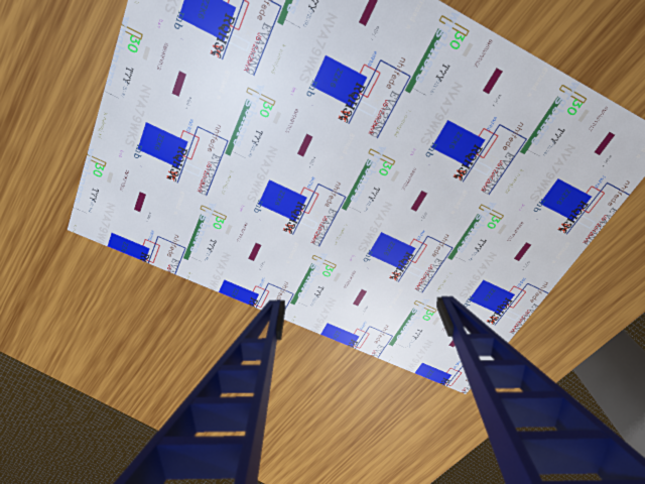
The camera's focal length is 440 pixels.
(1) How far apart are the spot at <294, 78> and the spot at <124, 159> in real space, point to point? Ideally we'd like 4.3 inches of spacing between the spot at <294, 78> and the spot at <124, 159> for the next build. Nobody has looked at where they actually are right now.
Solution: 4.4 inches
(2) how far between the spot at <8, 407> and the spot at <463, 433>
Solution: 65.9 inches
